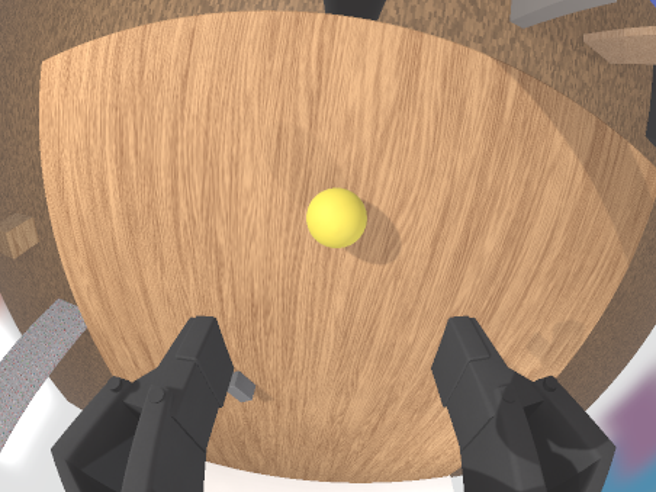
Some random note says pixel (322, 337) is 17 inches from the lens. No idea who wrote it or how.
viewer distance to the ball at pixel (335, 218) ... 9 inches
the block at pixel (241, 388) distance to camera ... 15 inches
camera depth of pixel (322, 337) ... 14 inches
